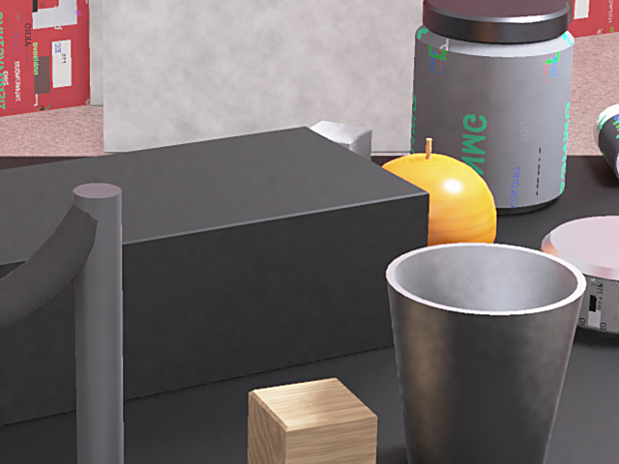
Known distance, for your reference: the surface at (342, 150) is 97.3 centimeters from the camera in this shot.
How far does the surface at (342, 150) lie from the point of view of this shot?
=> 97.3 centimeters
